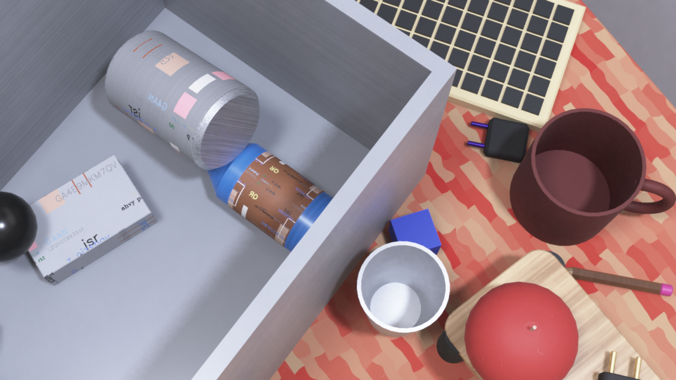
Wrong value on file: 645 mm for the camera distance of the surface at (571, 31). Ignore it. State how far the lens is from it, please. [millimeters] 850
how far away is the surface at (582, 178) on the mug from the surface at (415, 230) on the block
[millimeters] 163
